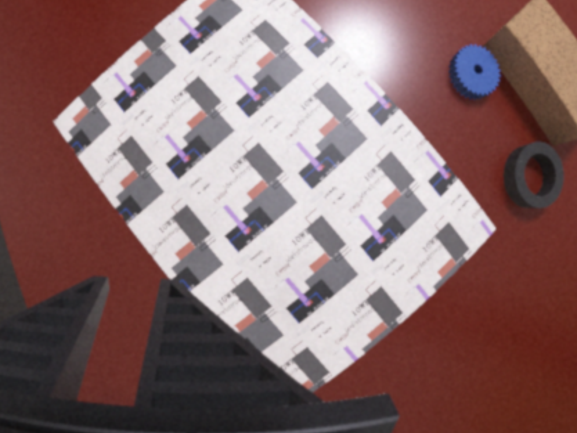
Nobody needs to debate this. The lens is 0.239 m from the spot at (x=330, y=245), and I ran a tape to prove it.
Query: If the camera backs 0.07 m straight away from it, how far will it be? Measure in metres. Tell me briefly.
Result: It works out to 0.309 m.
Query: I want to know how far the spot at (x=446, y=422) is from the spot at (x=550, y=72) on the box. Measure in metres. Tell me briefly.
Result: 0.224 m
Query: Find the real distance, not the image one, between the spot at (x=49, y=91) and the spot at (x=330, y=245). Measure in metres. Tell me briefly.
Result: 0.209 m
